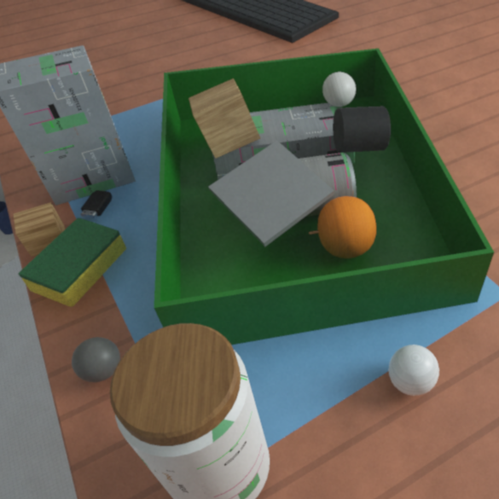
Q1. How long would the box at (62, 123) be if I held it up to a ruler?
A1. I'd say 16.3 cm.

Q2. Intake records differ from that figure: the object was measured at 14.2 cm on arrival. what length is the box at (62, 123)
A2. It's 14.2 cm long.

